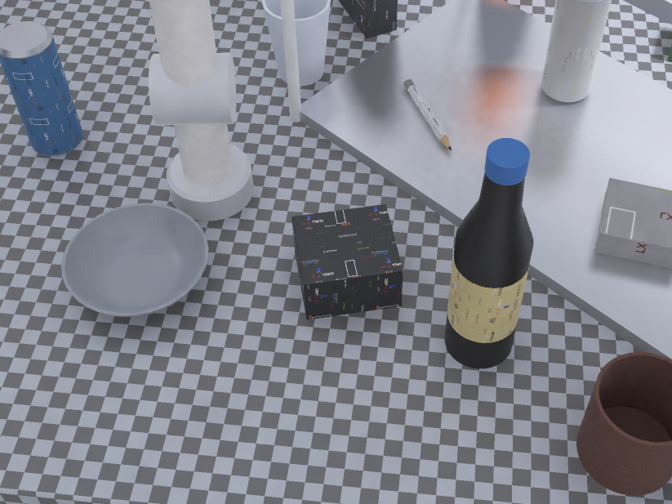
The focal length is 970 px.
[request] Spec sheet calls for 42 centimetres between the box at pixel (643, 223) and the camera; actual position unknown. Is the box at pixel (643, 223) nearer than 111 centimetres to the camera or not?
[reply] yes
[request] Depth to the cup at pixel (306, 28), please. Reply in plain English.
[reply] About 99 centimetres.
